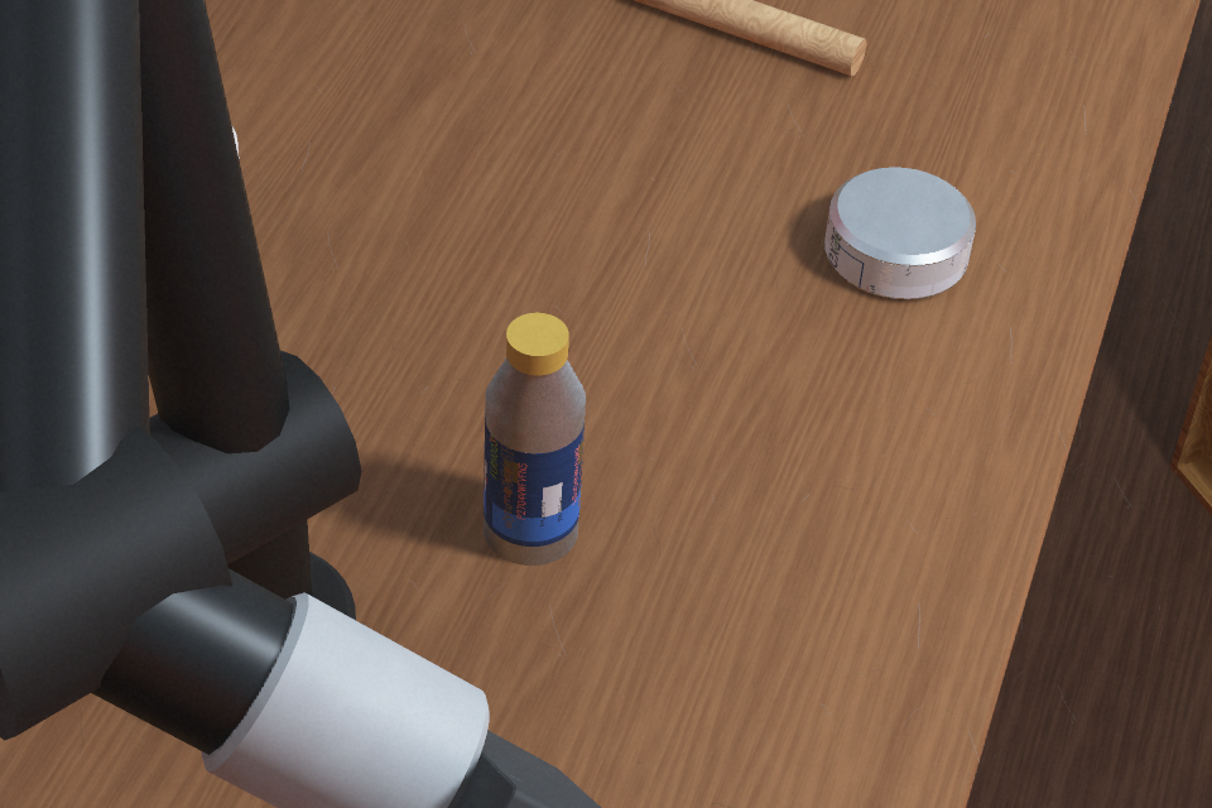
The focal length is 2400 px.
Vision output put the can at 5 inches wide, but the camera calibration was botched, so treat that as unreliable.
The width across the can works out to 3 inches.
